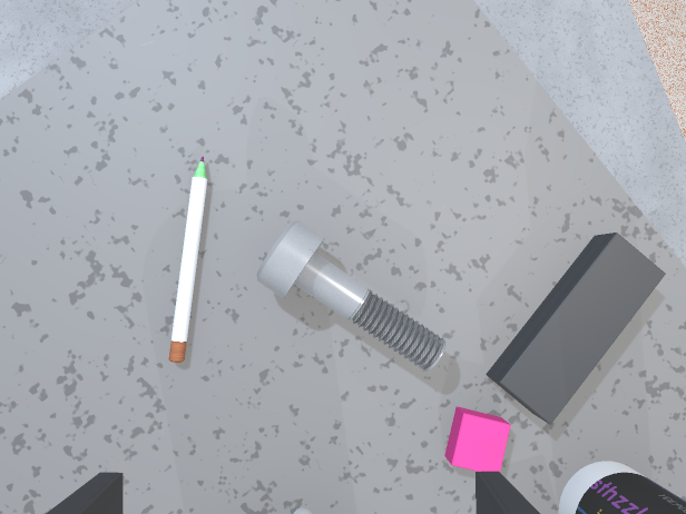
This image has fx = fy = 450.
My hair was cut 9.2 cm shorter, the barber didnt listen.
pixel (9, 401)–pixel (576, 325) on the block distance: 30 cm
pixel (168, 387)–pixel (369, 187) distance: 16 cm
